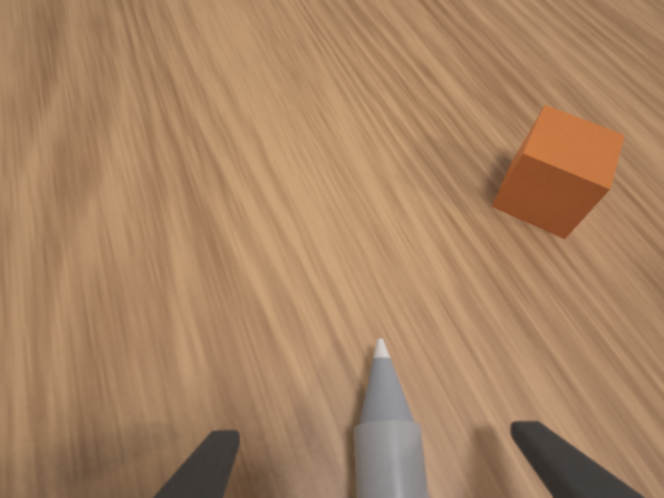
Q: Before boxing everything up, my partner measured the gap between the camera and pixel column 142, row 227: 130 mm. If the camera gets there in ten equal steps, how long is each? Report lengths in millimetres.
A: 13 mm
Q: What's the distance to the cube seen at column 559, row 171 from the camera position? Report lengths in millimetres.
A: 122 mm
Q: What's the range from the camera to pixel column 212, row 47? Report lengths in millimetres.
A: 177 mm
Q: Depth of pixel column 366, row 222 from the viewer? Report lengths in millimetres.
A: 136 mm
